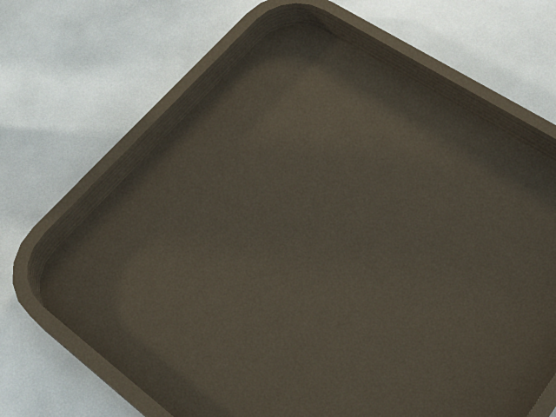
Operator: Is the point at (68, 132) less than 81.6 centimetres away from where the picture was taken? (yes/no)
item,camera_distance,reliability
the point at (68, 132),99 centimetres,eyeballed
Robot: Yes
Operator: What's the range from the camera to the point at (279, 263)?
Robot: Approximately 40.5 centimetres
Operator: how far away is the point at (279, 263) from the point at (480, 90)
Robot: Approximately 13.6 centimetres
